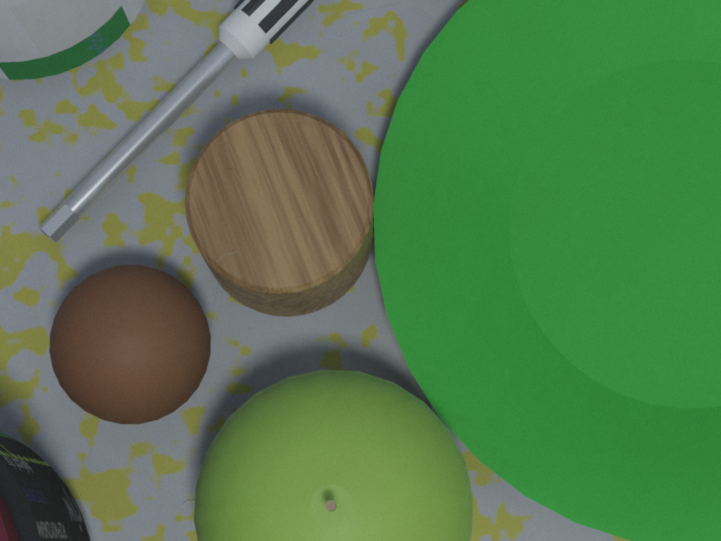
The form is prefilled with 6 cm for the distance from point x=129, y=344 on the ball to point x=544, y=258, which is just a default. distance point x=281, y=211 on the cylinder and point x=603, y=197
9.9 cm

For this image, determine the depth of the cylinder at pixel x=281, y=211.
43 cm

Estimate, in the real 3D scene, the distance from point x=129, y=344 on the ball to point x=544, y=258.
12 cm

